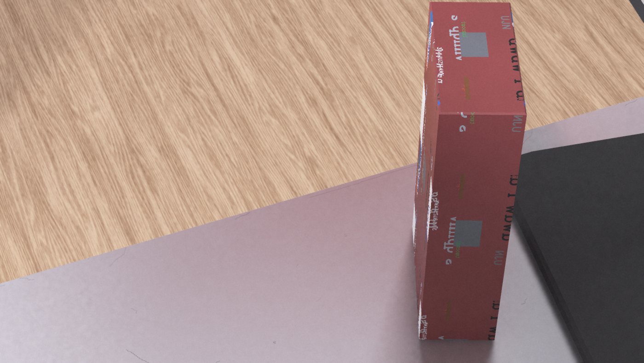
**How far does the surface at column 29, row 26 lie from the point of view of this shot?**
Roughly 211 centimeters

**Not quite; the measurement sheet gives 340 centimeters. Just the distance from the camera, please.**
340 centimeters

